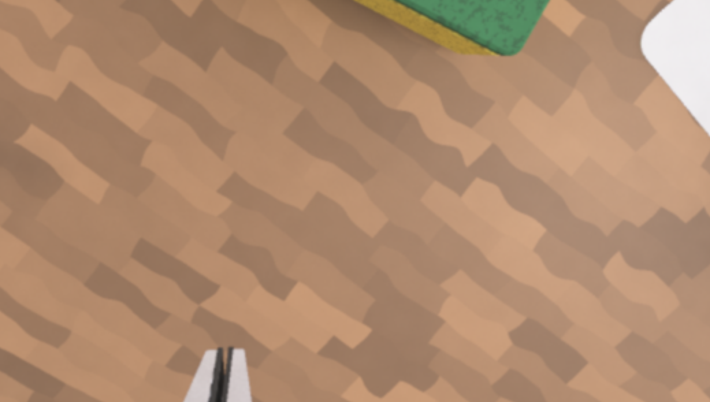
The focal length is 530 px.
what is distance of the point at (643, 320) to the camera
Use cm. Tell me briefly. Depth: 21.7 cm.
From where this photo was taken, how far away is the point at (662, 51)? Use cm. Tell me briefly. Close to 18.7 cm.
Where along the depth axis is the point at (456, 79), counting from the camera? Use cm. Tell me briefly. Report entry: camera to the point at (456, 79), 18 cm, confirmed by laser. 18 cm, as you mentioned.
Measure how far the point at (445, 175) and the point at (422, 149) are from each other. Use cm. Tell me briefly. Straight line: 1.3 cm.
